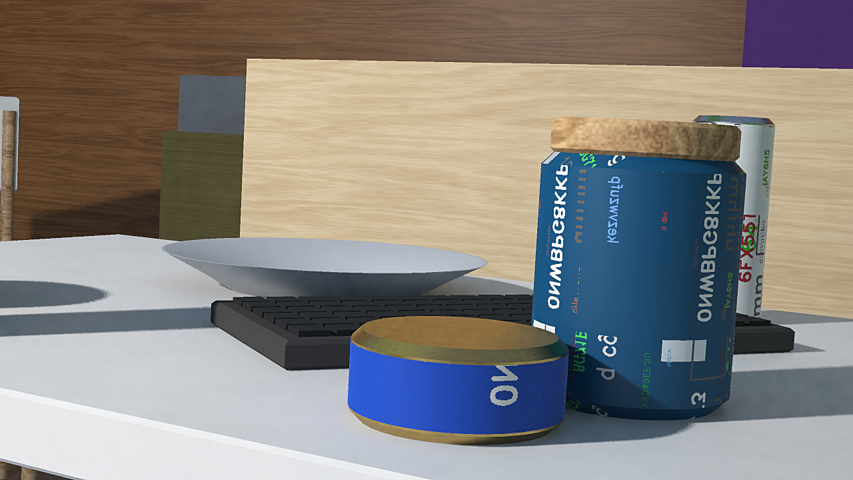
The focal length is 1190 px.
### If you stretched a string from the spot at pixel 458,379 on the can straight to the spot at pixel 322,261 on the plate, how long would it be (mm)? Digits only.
508

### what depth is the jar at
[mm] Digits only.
473

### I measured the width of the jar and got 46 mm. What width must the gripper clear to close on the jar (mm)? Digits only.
46

